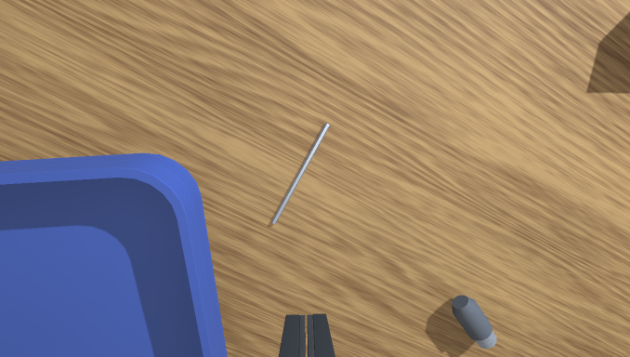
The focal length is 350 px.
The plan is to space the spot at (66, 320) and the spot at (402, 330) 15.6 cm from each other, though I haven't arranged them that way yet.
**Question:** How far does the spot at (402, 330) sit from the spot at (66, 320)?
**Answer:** 23.9 cm

